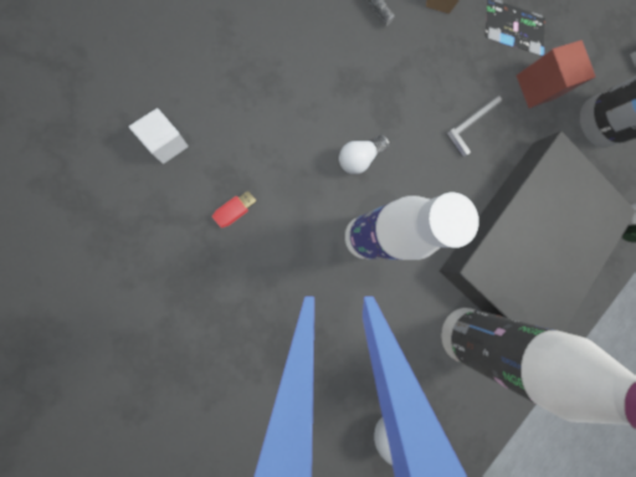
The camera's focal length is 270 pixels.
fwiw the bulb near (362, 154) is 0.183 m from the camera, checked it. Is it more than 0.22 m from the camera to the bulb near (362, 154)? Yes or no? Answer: No.
